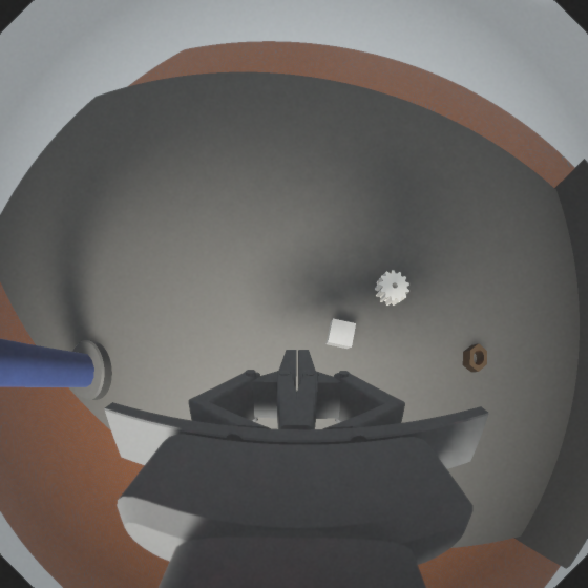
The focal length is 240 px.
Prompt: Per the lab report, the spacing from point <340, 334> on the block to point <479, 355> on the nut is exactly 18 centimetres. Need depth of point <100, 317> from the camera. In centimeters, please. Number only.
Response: 26

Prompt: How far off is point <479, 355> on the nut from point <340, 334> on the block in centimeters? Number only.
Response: 18

